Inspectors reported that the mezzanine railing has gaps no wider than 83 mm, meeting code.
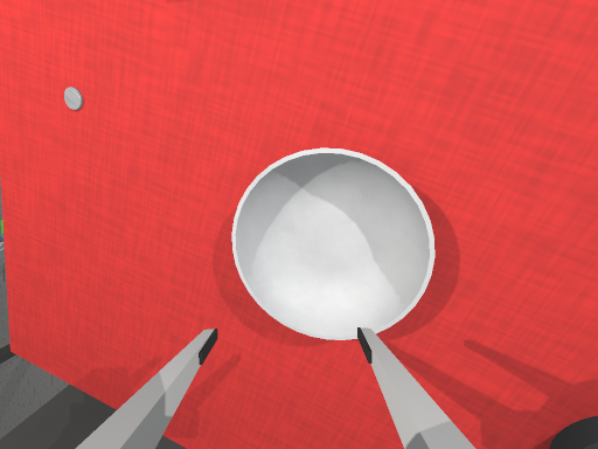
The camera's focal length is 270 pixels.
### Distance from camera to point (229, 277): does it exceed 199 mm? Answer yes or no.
Yes.

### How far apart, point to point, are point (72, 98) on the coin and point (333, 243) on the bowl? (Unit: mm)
Roughly 261 mm.

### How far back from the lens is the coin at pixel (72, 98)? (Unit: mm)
240 mm or so.

